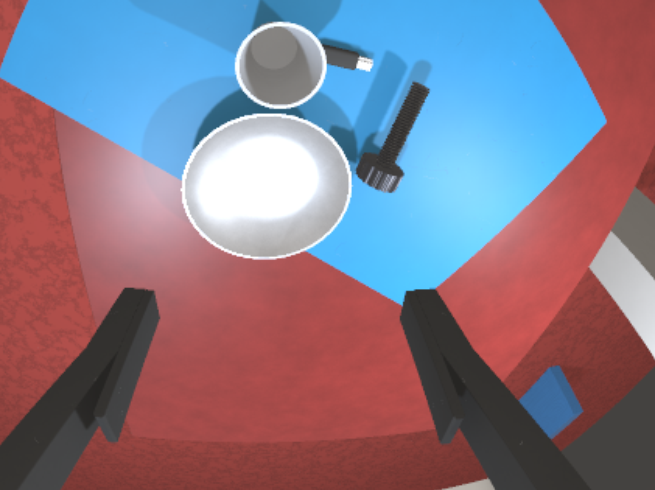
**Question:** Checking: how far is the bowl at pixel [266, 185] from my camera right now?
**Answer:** Roughly 42.8cm.

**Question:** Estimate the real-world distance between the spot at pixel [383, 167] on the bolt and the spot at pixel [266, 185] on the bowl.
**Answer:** Roughly 12.5cm.

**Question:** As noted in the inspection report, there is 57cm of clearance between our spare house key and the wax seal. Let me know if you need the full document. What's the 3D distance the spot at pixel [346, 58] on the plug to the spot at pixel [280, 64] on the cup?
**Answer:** Roughly 6.1cm.

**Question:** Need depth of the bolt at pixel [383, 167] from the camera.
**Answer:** Roughly 40.6cm.

